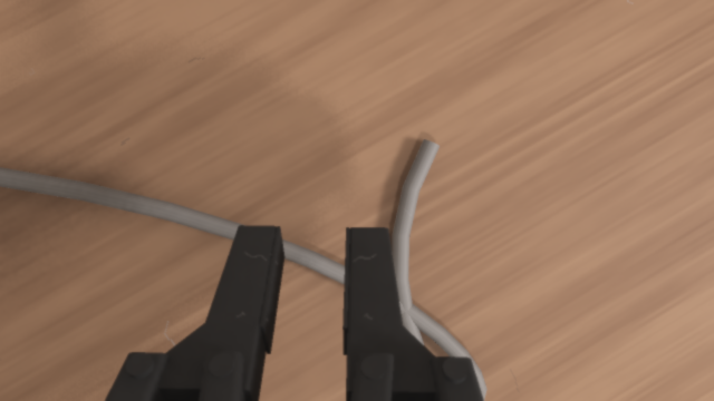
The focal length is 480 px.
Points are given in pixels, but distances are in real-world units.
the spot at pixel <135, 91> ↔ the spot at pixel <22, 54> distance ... 37 millimetres.
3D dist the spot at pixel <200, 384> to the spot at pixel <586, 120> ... 167 millimetres.
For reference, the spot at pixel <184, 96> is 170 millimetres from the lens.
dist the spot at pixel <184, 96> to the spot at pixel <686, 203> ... 202 millimetres.
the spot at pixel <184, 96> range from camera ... 170 millimetres.
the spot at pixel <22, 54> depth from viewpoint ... 162 millimetres.
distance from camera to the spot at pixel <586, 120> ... 189 millimetres.
